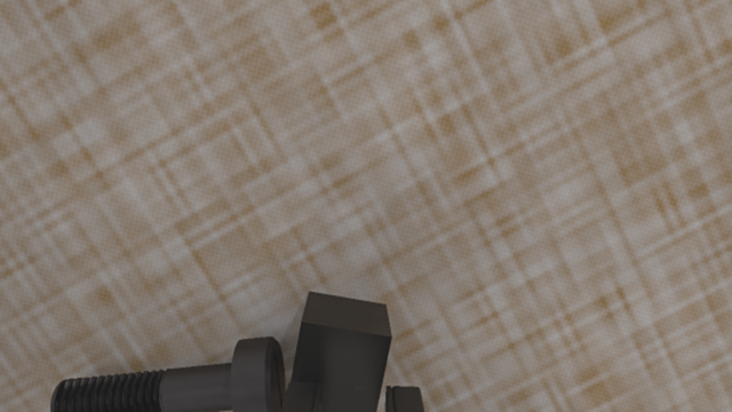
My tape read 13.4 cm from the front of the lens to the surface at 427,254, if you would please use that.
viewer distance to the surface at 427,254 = 13.4 cm
